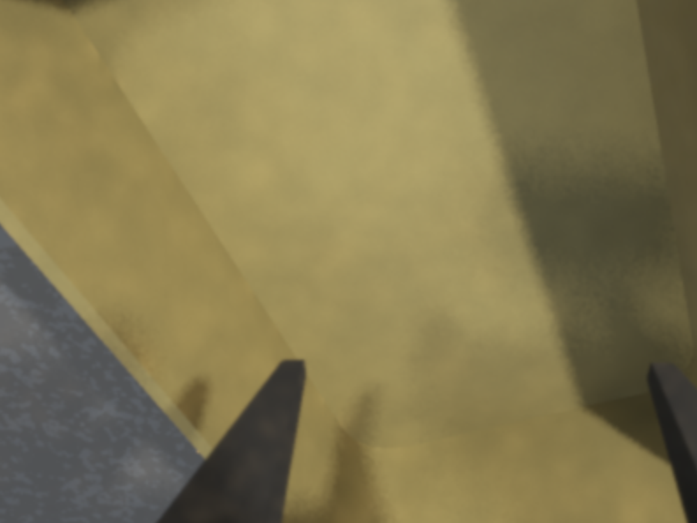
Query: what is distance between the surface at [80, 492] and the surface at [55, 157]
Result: 25 centimetres
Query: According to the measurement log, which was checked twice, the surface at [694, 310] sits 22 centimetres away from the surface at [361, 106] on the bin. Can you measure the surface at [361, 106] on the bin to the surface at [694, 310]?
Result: 22 centimetres
